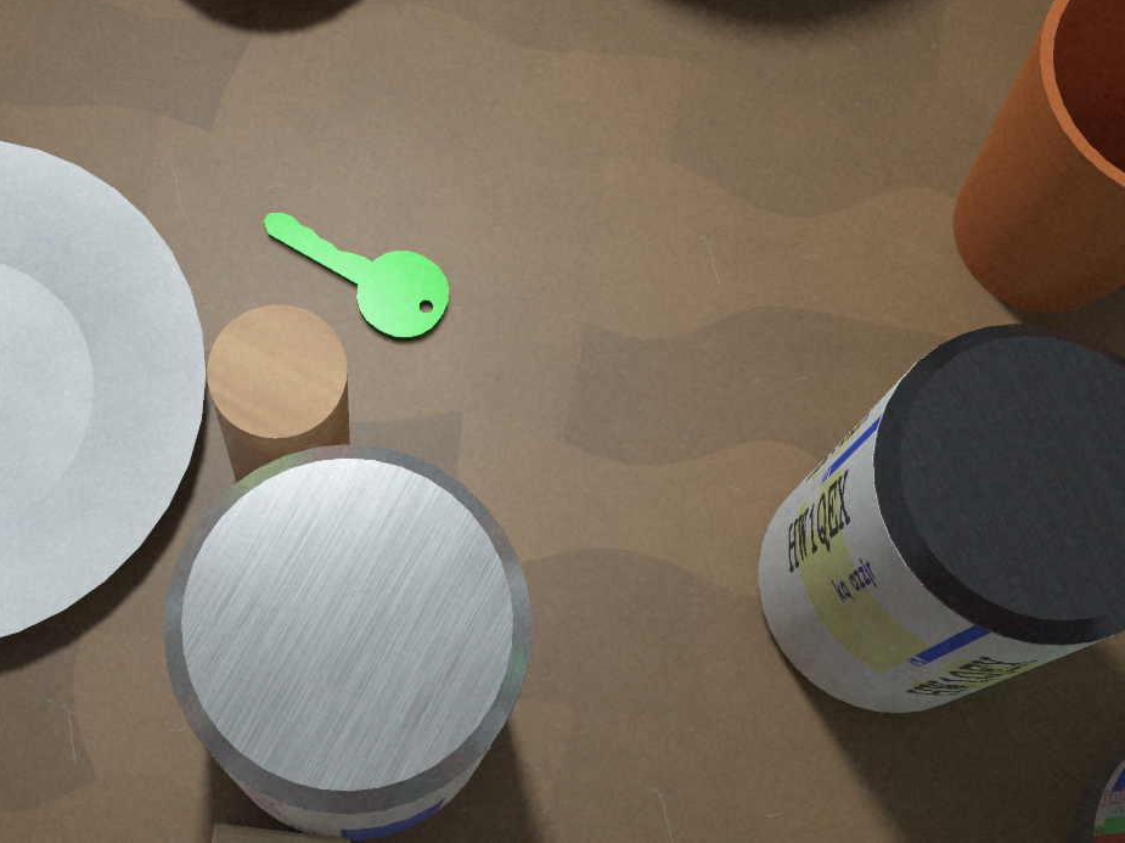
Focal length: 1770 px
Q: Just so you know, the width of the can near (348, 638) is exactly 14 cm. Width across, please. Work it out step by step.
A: Physical size = 14.0 cm (given)
There's nothing to calculate: the width is 14.0 cm.
